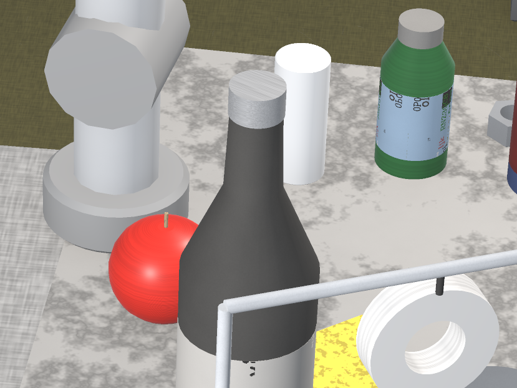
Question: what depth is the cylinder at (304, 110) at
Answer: 6.7 ft

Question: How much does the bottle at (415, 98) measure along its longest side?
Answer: 0.4 ft

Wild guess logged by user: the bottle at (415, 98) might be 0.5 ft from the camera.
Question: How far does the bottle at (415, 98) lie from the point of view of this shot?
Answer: 6.7 ft

